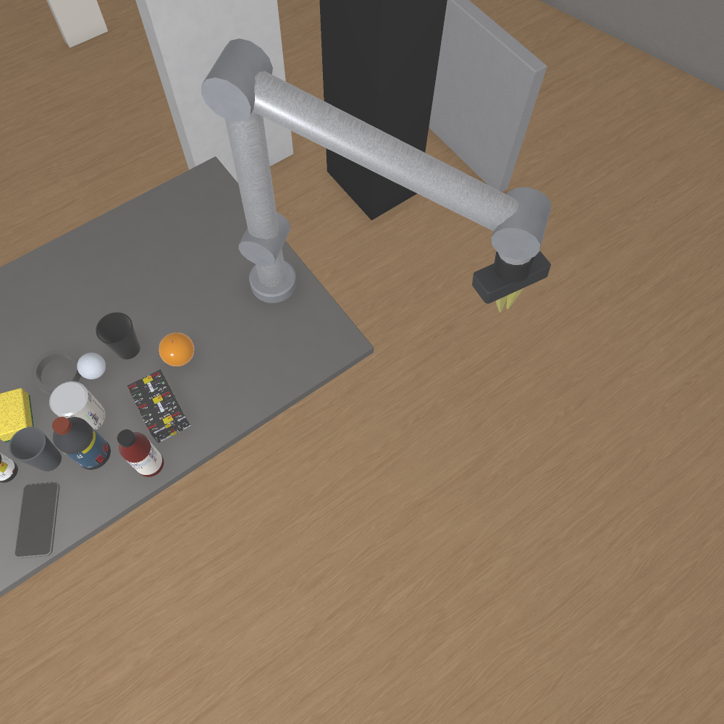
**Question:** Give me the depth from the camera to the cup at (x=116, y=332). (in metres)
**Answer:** Approximately 1.43m

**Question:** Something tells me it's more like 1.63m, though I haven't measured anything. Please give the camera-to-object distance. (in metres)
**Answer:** Approximately 1.43m

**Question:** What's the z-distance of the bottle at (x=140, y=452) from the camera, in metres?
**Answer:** Approximately 1.22m

